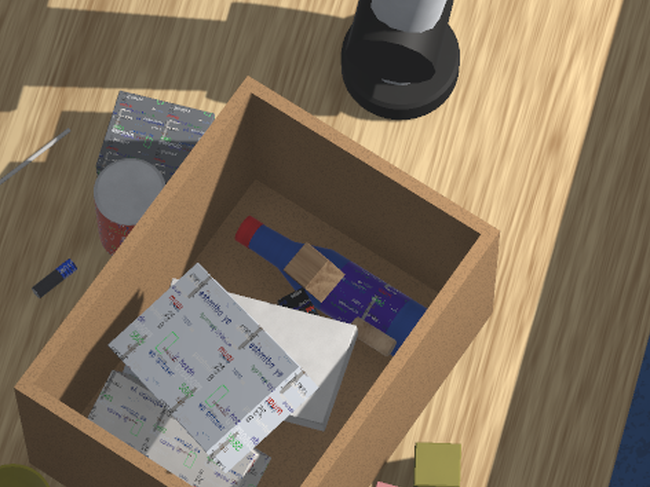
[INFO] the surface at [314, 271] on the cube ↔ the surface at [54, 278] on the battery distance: 0.32m
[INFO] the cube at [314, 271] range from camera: 4.12m
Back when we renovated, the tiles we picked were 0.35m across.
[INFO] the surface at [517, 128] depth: 4.37m
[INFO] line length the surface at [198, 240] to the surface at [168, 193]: 0.18m
